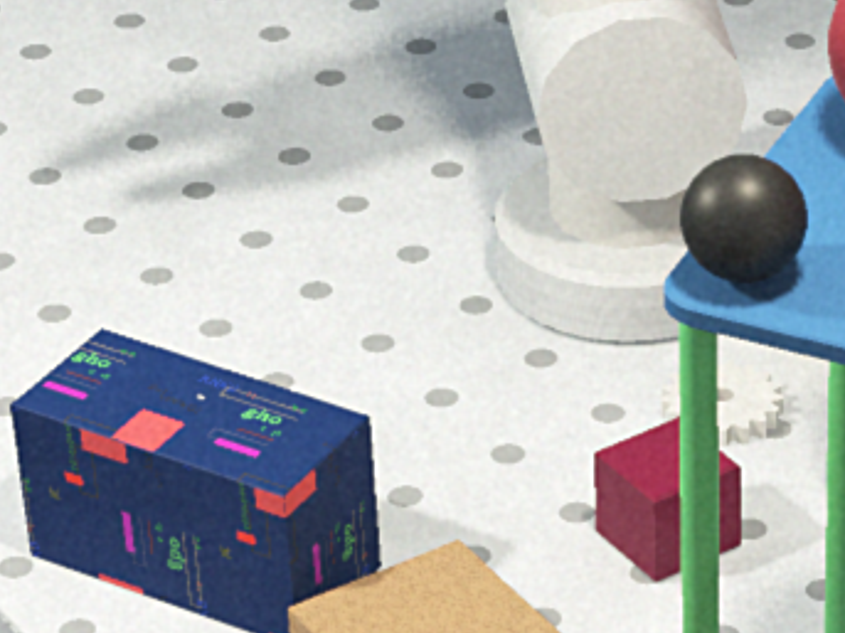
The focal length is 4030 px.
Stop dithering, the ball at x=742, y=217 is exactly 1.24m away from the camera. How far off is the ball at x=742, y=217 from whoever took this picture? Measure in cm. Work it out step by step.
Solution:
Depth ≈ 124.0 cm (from the question)
So the depth is 124.0 cm.
